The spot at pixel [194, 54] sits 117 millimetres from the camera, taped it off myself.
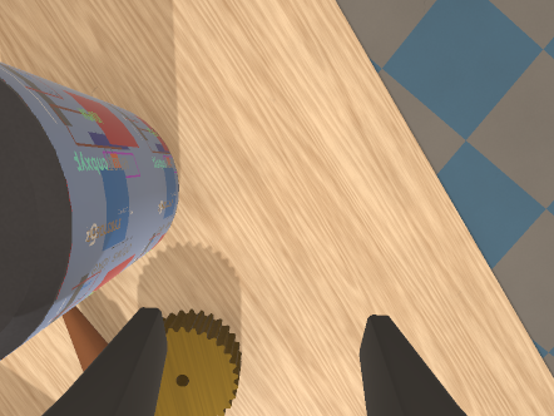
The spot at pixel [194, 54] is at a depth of 117 millimetres.
